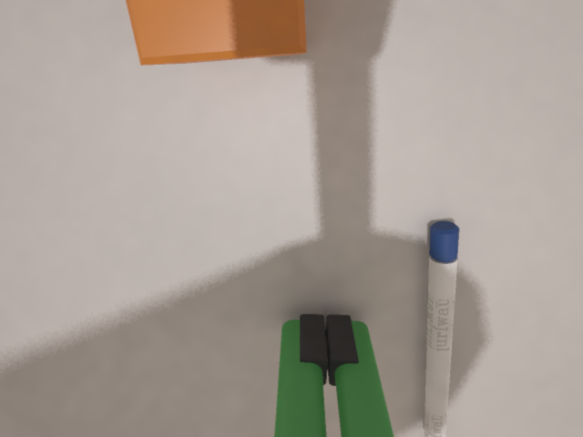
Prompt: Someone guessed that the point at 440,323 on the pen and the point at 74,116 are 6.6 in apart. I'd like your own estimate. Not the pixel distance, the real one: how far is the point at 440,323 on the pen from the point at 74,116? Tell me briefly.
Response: The distance is about 5.2 in.

